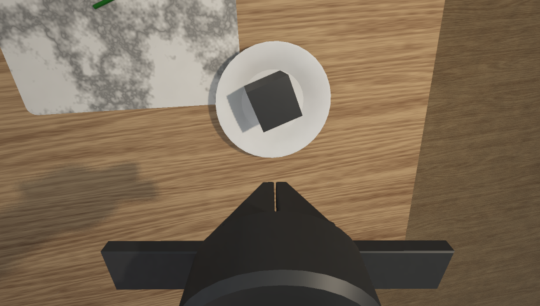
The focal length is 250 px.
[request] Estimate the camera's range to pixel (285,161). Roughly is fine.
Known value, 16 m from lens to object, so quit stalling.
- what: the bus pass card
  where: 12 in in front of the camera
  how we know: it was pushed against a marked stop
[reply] Roughly 16 in. The 16 m figure must have the wrong number or unit.
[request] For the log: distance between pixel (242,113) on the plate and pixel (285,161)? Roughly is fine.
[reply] 4 in
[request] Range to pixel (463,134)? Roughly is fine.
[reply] 49 in
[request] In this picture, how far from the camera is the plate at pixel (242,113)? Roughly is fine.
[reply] 14 in
